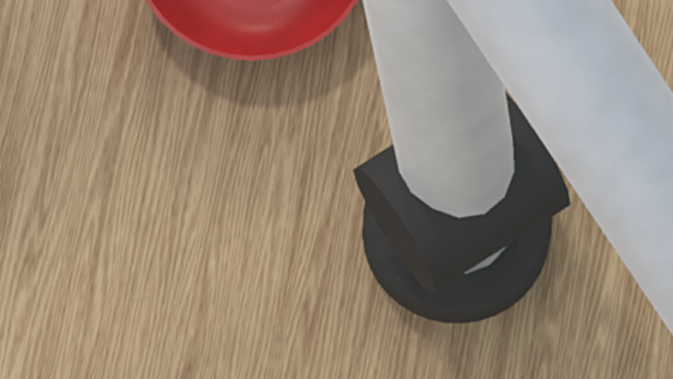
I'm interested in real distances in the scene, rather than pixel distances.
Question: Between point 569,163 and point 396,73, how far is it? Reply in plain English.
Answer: Going straight from point 396,73 to point 569,163 covers 0.23 m.

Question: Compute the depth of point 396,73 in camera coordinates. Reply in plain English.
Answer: Point 396,73 has a depth from the camera of 2.26 m.

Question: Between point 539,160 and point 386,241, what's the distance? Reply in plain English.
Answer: The segment joining point 539,160 and point 386,241 has a length of 0.15 m.

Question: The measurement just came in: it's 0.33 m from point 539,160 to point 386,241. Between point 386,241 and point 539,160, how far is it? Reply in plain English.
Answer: The segment joining point 539,160 and point 386,241 has a length of 0.33 m.

